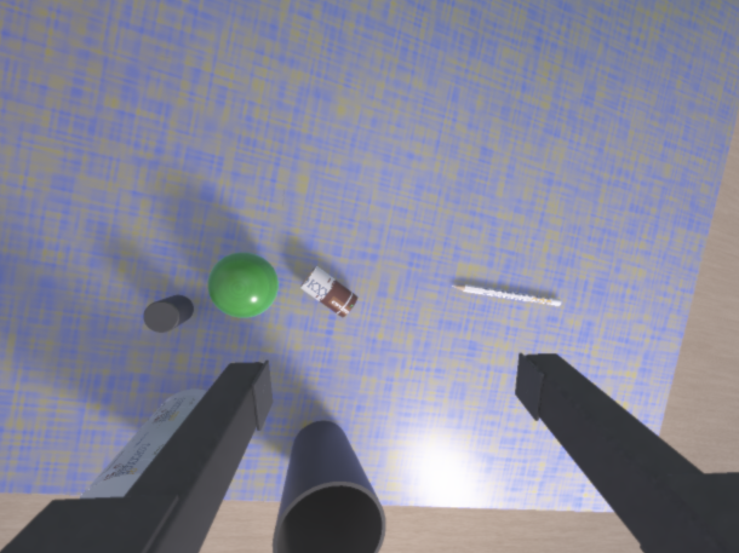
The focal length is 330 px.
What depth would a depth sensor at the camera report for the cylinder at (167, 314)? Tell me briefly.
It's roughly 26.3 cm from the lens.

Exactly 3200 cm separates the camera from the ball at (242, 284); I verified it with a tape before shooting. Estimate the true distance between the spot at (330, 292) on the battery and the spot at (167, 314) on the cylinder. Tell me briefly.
Just about 13.2 cm.

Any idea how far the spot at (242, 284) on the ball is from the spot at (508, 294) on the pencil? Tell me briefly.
About 27.6 cm, straight-line.

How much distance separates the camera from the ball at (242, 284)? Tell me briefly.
It looks closer to 25.8 cm, so I'd double-check that 3200 cm.

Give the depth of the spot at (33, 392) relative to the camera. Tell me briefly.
The camera is 28.2 cm from the spot at (33, 392).

